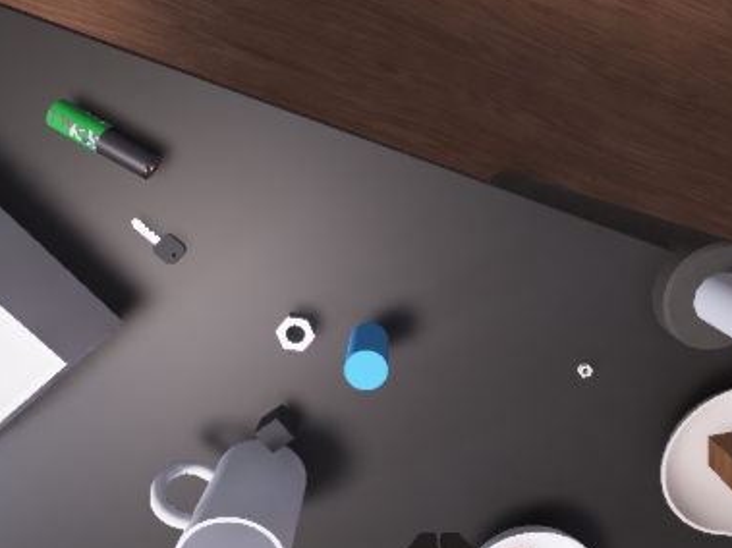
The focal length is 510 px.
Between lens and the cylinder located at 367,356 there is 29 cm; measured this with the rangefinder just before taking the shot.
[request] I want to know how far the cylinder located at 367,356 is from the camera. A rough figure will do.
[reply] I'll go with the given 29 cm.
